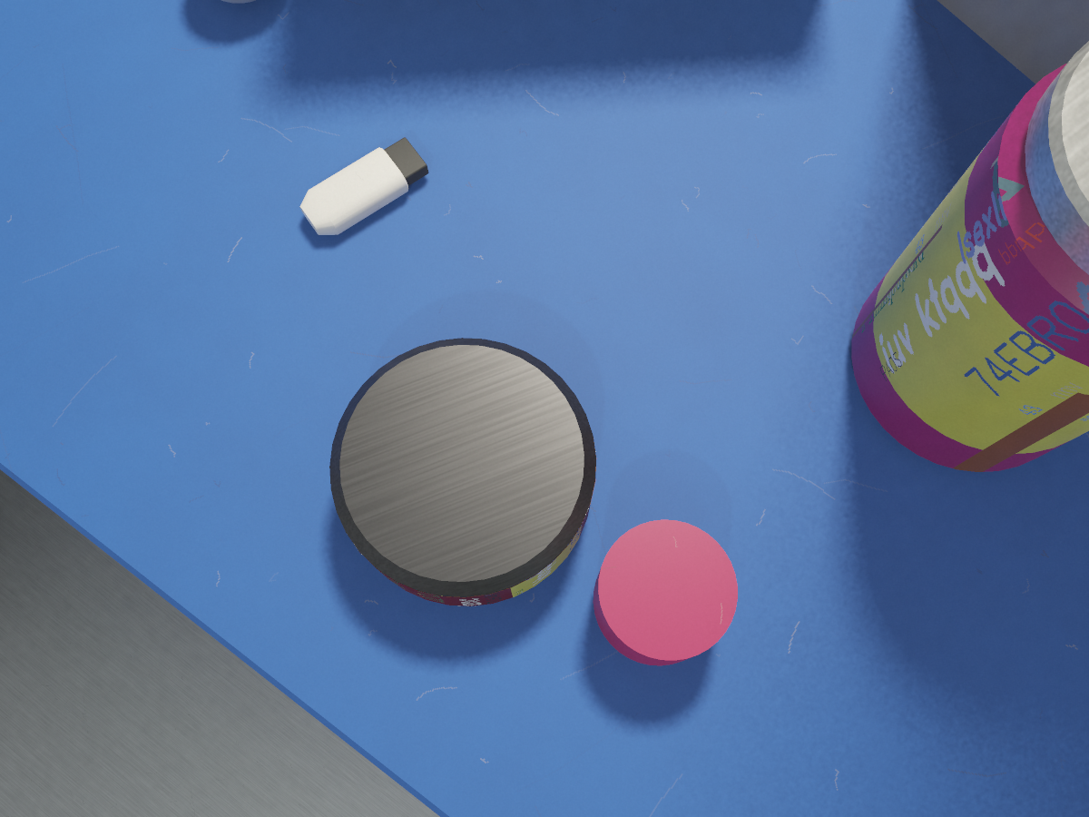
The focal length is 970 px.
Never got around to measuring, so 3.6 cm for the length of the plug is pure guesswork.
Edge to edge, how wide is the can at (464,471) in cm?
About 8.5 cm
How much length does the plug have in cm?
About 4.8 cm
